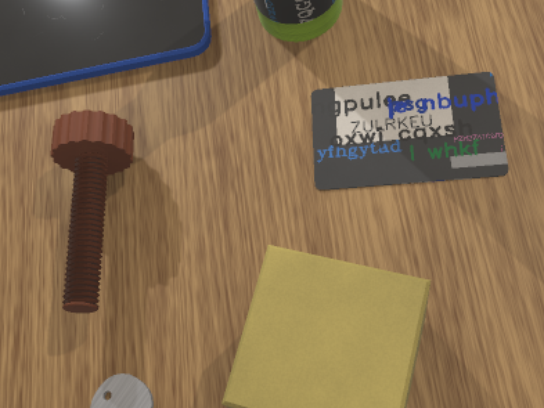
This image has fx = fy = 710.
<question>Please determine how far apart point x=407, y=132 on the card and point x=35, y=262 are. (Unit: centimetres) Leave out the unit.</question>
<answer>18.9</answer>
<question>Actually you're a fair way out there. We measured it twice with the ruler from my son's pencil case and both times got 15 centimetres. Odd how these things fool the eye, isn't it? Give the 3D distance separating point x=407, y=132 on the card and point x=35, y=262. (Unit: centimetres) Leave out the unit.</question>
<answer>15</answer>
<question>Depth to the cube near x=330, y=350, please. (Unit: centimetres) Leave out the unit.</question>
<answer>19.2</answer>
